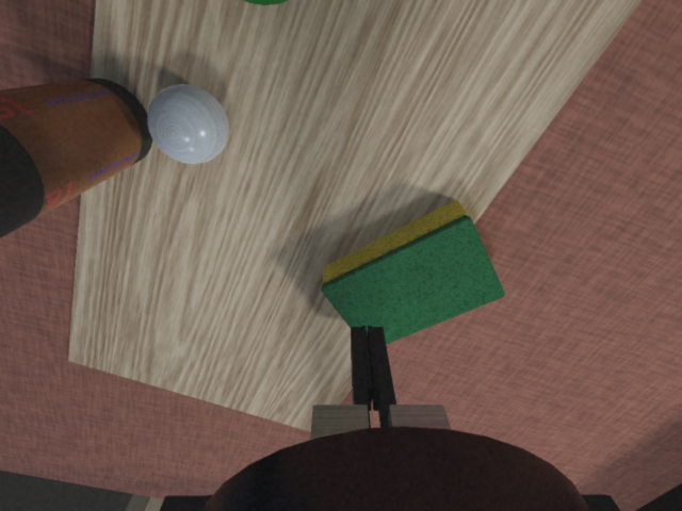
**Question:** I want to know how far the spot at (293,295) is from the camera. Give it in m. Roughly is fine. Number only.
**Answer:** 0.29

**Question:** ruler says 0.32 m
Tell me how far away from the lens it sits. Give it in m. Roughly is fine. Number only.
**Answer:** 0.32

